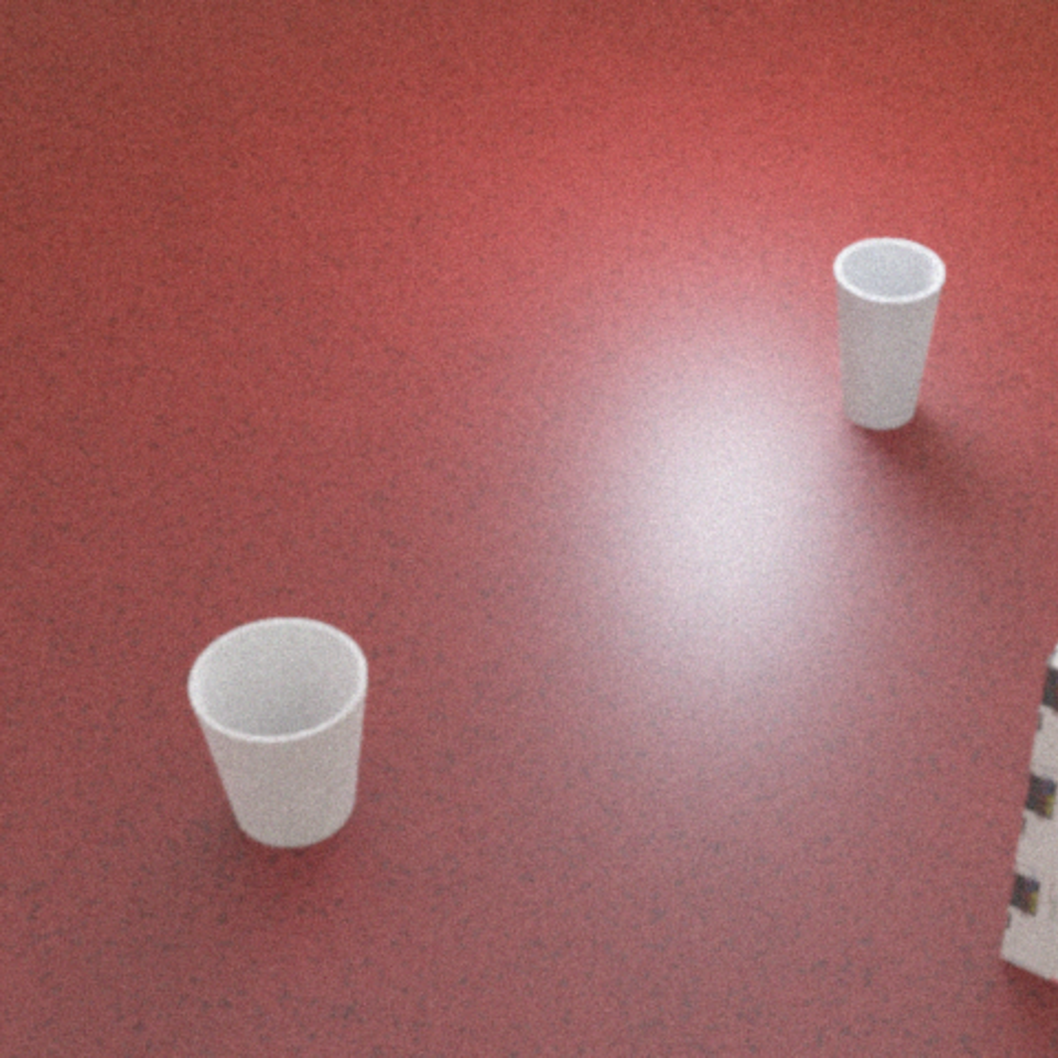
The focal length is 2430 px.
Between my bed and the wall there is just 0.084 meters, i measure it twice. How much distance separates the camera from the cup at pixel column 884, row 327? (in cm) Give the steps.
Actual span ≈ 5.6 cm
Edge pixels: (840, 335), (929, 335)
Span in pixels = 929 - 840 = 89 px
Depth = focal length · actual span / span in pixels = 2430 · 5.6 / 89 = 152.9 cm
